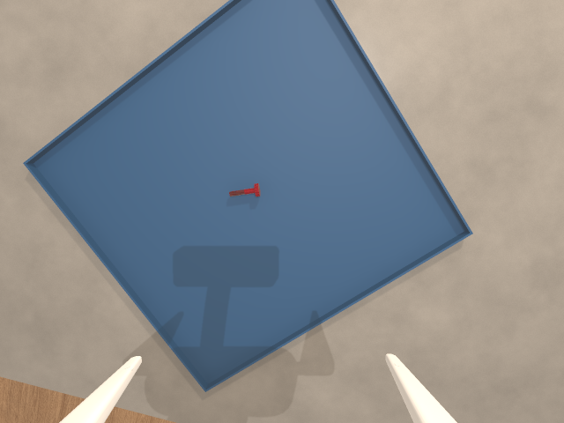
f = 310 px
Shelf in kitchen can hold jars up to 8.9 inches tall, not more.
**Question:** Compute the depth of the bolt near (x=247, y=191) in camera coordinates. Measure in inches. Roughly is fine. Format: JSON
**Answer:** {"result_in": 11}

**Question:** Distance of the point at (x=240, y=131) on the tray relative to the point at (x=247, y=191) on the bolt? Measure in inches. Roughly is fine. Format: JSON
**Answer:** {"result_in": 2}

